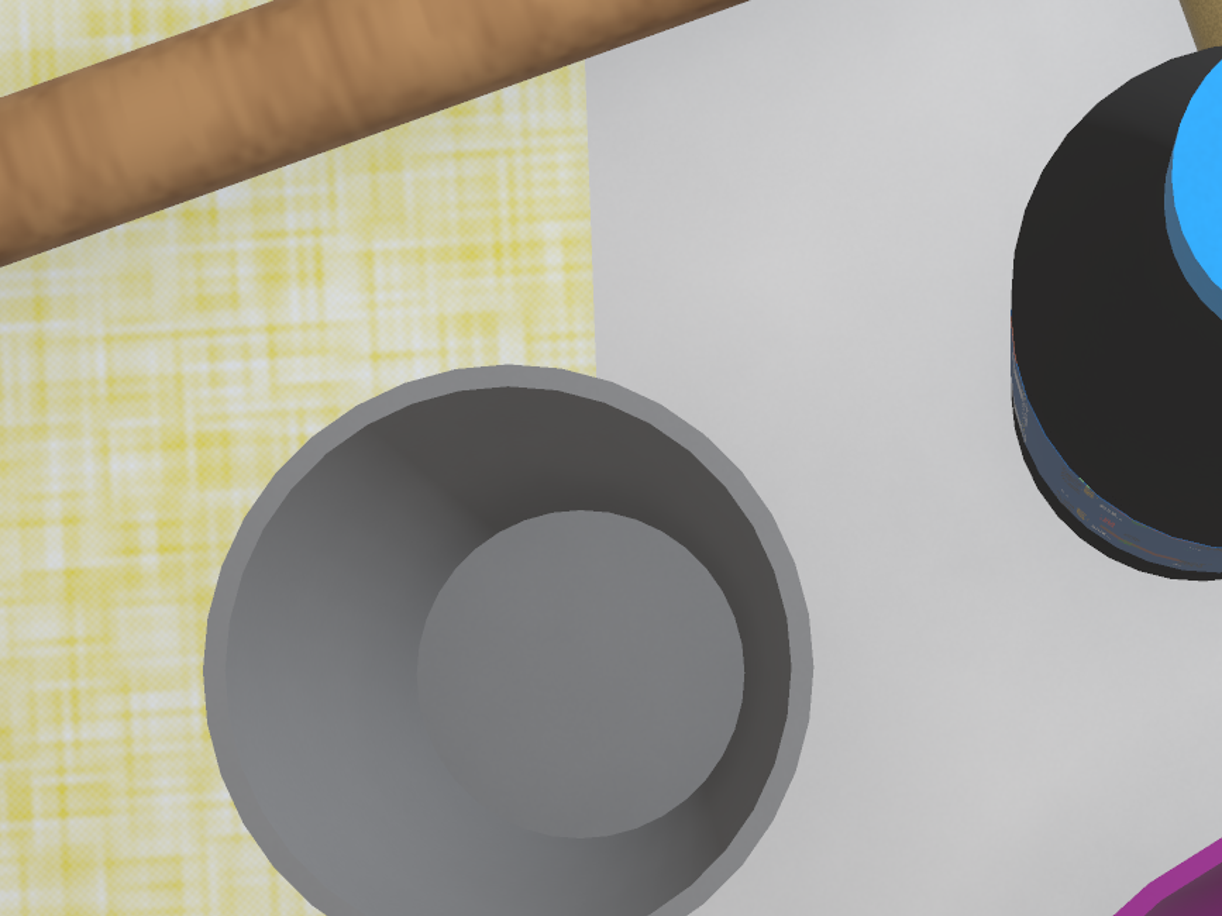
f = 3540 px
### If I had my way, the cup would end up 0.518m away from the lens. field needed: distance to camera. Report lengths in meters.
0.556

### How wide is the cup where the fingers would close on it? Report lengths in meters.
0.082

